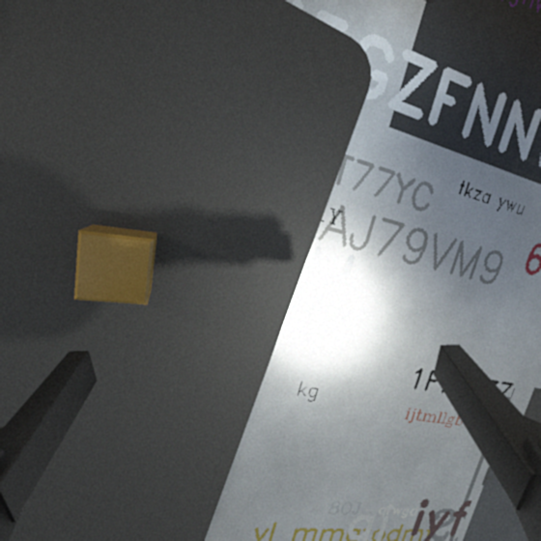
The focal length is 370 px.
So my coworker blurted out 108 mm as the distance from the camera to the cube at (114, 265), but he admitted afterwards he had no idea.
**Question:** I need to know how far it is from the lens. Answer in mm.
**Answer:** ~126 mm

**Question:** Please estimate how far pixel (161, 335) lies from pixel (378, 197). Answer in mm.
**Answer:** ~117 mm

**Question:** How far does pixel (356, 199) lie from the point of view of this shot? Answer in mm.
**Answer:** ~170 mm

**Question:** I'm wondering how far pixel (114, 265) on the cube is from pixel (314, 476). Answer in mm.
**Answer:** ~153 mm

